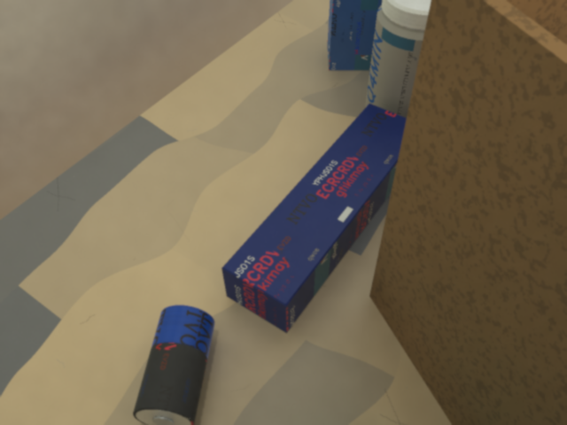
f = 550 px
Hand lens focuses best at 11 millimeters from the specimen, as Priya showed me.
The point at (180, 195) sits 418 millimeters from the camera.
